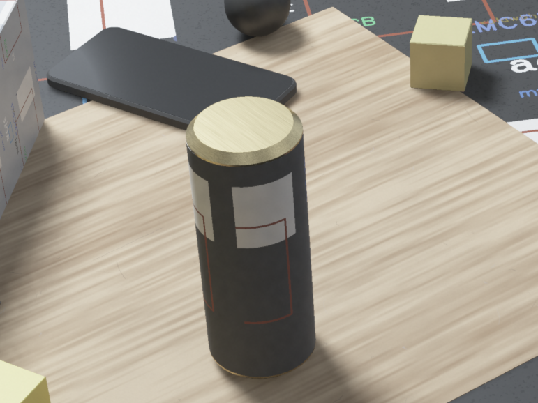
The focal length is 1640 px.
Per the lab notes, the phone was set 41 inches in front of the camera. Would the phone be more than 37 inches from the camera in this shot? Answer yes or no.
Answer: yes
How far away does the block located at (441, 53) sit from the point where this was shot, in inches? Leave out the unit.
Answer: 39
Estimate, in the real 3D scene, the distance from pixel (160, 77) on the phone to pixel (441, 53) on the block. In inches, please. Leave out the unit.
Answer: 7
